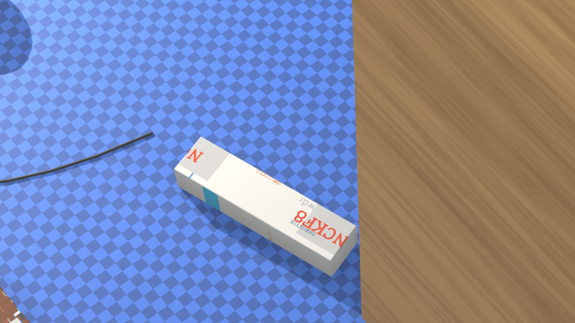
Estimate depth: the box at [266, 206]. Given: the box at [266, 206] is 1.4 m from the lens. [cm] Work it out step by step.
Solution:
Depth = 140.0 cm (as stated)
So the depth is 140.0 cm.
